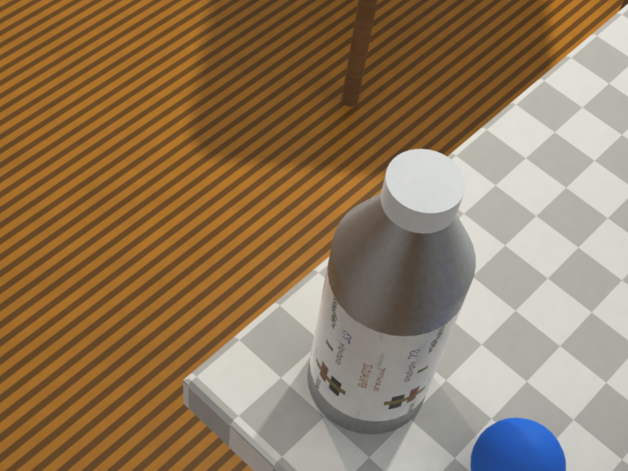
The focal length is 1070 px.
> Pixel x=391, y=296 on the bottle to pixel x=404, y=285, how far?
0.7 centimeters
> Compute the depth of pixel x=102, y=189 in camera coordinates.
159.5 centimeters
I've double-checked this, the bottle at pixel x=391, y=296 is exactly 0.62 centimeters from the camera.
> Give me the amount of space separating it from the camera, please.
It looks closer to 41.5 centimeters, so I'd double-check that 0.62 centimeters.
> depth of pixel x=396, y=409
49.1 centimeters
